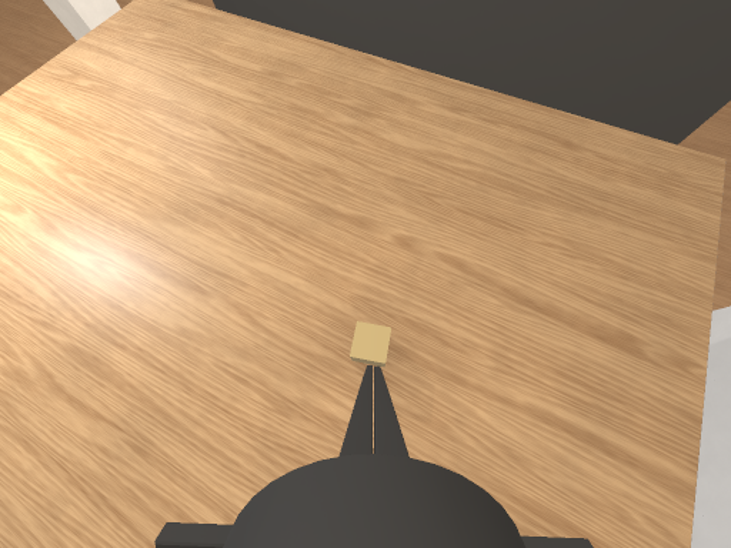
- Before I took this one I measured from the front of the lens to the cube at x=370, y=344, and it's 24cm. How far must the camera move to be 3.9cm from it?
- 20.1cm
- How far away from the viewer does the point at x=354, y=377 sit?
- 25.8cm
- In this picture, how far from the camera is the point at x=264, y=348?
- 27.1cm
